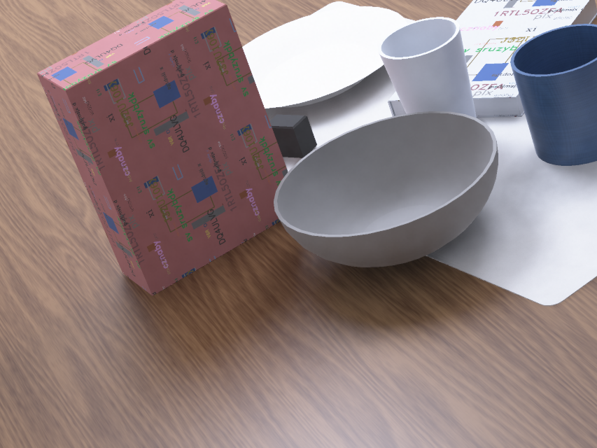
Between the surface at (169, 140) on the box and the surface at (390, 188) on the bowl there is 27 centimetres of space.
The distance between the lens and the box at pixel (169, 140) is 212 centimetres.
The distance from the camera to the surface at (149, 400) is 198 centimetres.
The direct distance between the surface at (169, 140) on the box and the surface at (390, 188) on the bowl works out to 27 centimetres.
